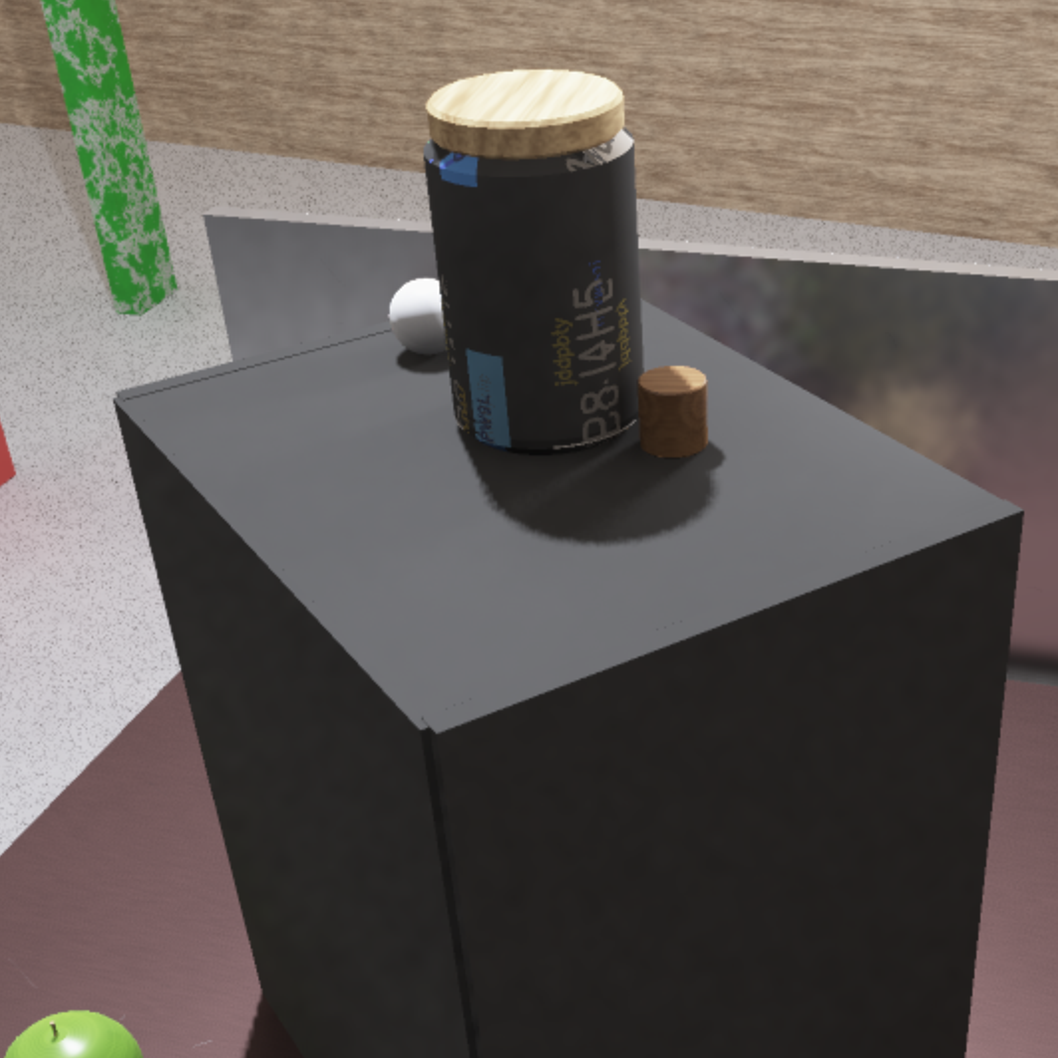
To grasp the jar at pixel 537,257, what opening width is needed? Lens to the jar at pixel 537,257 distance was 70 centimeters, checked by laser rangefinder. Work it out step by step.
Depth ≈ 70.0 cm, as given
Endpoints: (438, 267), (636, 257)
Apparent span = √((636 − 438)² + (267 − 257)²) = 198 px
Focal length ≈ 1640 px
True span = depth × apparent span / focal length = 70.0 × 198 / 1640 = 8.5 cm
